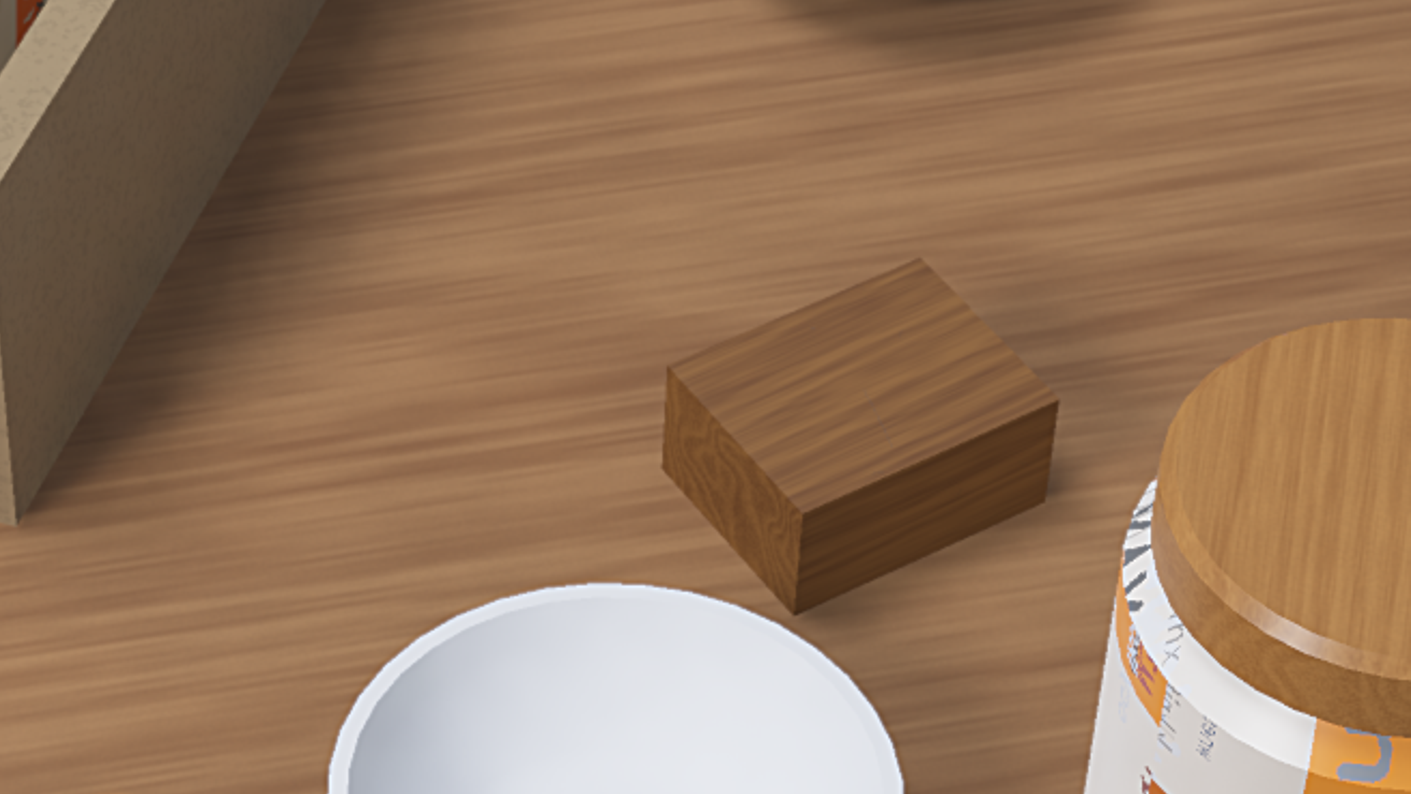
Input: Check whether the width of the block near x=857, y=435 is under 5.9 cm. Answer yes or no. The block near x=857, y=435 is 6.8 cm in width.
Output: no
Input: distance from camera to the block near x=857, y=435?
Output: approximately 90.5 cm
